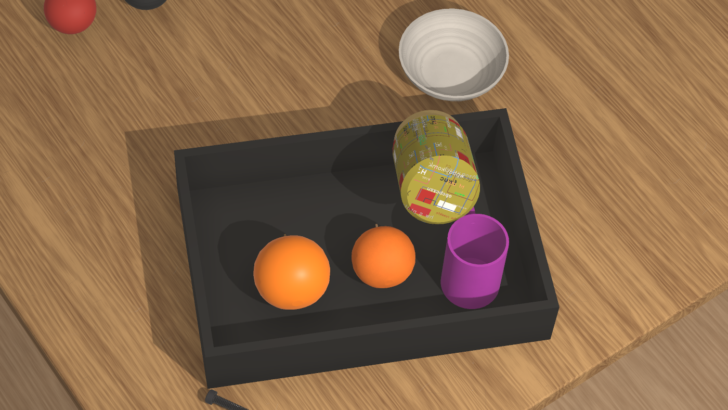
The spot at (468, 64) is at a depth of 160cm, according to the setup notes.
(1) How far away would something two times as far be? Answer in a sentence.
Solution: That comes to 320cm.
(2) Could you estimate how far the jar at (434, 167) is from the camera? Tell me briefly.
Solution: 141cm.
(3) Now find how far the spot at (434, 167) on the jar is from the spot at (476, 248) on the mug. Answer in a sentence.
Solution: I get 11cm.
